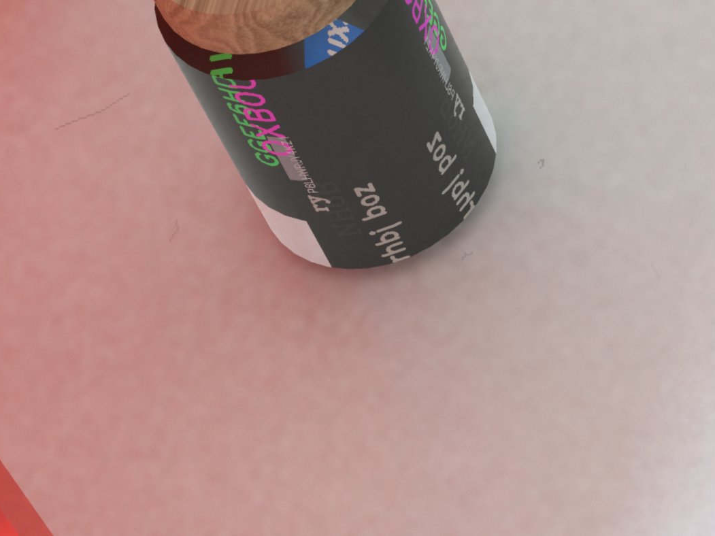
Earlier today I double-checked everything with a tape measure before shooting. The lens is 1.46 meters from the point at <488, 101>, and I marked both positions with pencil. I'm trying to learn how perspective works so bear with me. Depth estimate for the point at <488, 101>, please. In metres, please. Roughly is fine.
1.46 meters.
